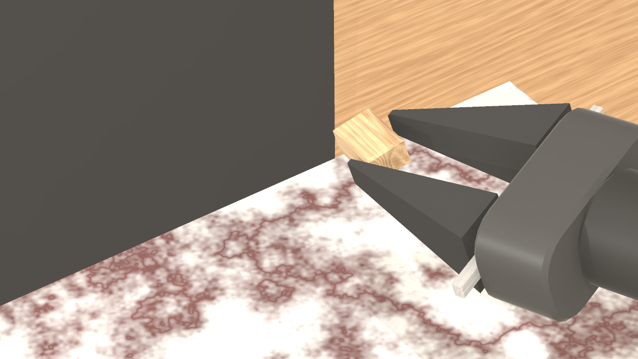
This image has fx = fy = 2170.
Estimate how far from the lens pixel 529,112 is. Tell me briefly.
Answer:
I'd estimate 106.6 cm.
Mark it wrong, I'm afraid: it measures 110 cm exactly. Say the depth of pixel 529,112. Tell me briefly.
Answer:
According to the information above, 110 cm.
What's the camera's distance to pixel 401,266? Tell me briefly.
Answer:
Depth: 142 cm.
